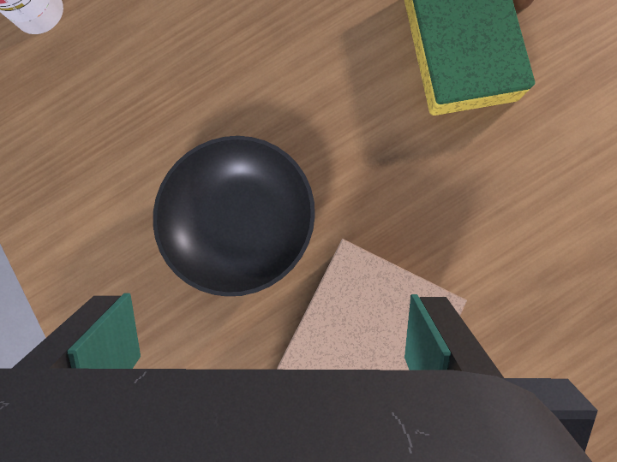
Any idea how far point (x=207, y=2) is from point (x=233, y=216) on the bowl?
About 0.192 m.
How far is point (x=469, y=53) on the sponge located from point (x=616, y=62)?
About 0.127 m.
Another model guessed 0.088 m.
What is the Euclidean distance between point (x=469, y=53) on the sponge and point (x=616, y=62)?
About 0.127 m.
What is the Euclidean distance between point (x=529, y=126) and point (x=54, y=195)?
About 0.384 m.
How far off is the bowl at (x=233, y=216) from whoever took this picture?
About 0.293 m.
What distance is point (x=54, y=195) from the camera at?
About 0.308 m.
